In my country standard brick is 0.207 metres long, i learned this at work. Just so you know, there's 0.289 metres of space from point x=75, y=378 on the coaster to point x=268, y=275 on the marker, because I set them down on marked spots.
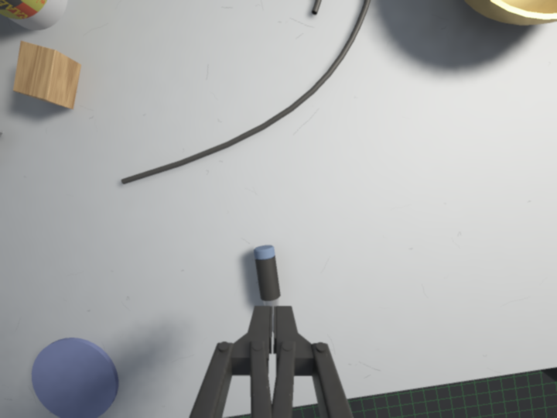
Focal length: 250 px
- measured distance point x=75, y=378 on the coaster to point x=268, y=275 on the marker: 0.289 metres
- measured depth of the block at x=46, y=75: 0.252 metres
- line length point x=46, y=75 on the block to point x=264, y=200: 0.256 metres
